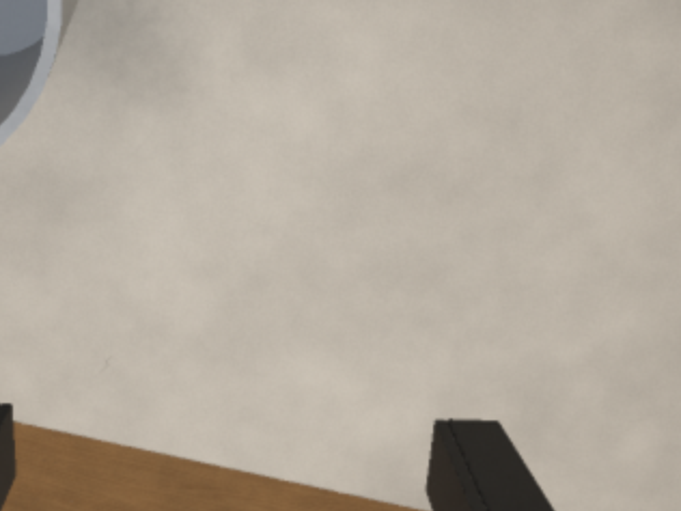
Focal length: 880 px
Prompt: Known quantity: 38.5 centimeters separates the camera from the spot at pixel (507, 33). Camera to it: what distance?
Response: 38.5 centimeters.

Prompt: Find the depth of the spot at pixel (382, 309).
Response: 42.3 centimeters.

